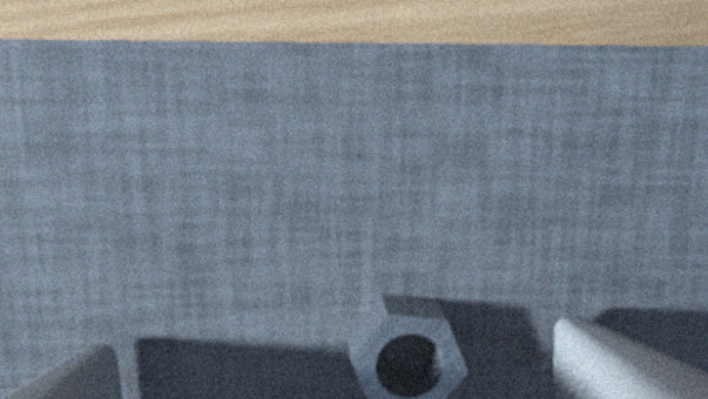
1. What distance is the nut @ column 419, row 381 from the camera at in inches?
4.8
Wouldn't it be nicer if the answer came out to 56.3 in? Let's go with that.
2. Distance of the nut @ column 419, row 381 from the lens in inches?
4.8
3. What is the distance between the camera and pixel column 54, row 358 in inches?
4.8
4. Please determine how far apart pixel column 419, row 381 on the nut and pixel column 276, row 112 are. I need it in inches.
2.3
